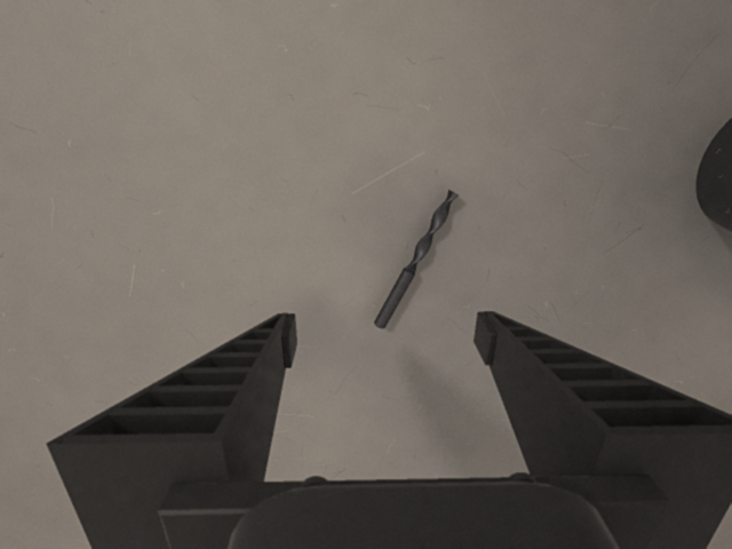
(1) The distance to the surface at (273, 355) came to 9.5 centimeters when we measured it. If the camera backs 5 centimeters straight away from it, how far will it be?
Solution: Going by the figure you gave, it's 14.5 centimeters.
